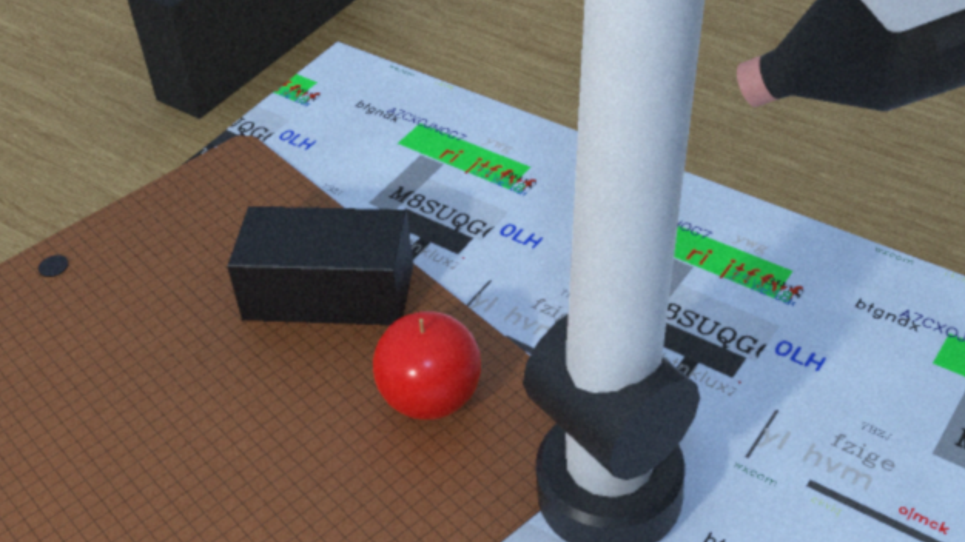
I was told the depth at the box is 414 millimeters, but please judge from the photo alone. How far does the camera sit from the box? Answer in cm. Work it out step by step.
True size: about 7.8 cm
Edge pixels: (319, 322), (321, 208)
Size in pixels = sqrt((321 - 319)^2 + (322 - 208)^2) = 114 px
Focal length: about 1280 px
Distance from the camera = focal length * true size / size in pixels = 1280 * 7.8 / 114 = 87.6 cm
